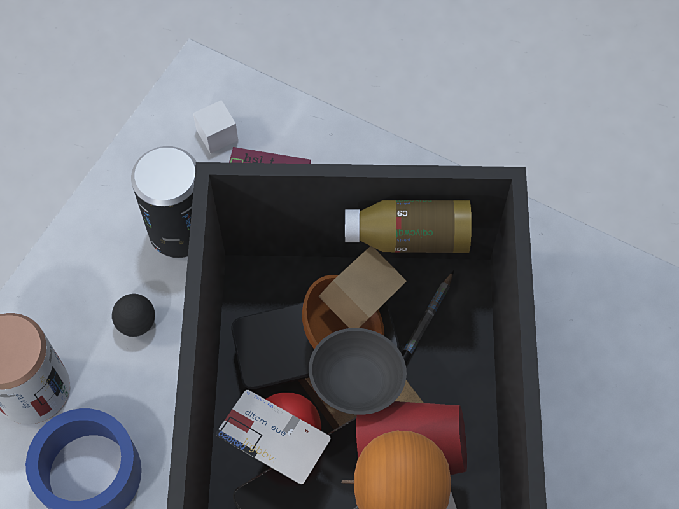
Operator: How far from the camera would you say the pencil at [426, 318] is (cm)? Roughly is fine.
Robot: I'd say 115 cm.
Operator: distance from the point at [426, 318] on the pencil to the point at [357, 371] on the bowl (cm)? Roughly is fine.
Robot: It's about 16 cm.
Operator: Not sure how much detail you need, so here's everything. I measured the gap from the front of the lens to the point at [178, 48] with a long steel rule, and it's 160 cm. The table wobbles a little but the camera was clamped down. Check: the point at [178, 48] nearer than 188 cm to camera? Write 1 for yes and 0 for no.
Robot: 1
